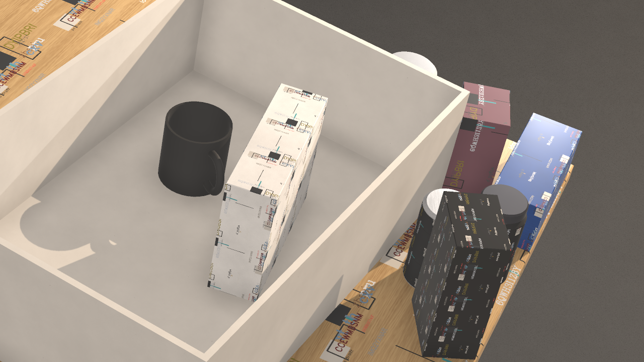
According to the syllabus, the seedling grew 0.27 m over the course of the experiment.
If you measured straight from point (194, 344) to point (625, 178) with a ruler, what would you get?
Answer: 1.9 m
